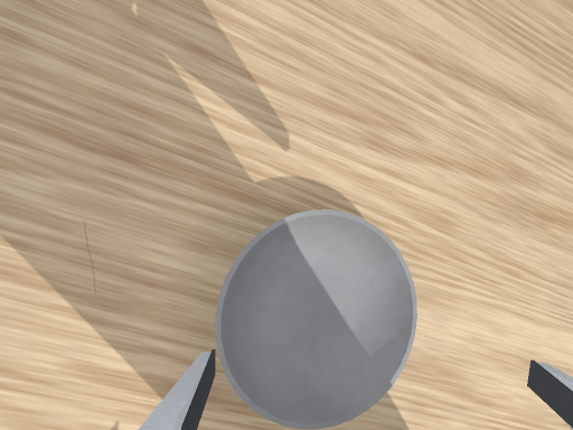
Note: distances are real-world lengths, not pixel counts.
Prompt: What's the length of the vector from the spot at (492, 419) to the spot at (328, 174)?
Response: approximately 8.9 inches

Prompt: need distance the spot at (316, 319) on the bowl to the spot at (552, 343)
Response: approximately 8.3 inches

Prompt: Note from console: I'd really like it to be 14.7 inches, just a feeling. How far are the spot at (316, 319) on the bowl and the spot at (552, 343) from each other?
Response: approximately 8.3 inches

